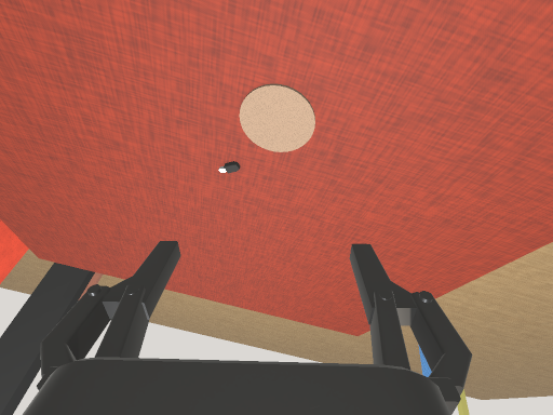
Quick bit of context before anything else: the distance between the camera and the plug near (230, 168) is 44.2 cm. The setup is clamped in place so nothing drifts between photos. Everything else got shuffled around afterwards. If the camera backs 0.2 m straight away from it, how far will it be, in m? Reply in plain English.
It works out to 0.642 m.
